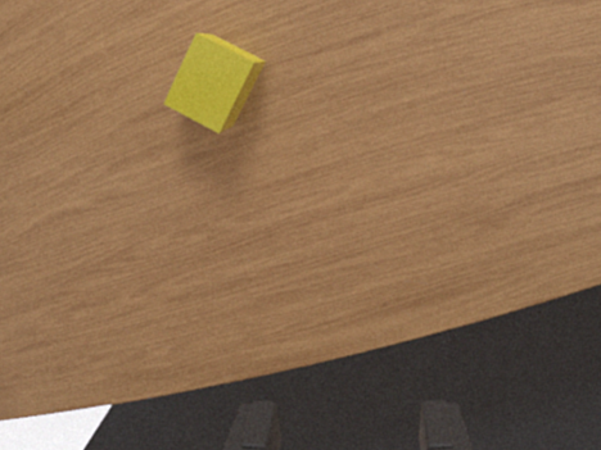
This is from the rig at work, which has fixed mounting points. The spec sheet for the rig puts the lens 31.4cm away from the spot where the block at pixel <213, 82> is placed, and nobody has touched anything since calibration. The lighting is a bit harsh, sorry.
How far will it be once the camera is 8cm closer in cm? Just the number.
23.4
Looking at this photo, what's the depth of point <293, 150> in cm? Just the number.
35.6
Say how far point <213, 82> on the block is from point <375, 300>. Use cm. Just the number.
20.1
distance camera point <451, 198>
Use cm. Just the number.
35.1
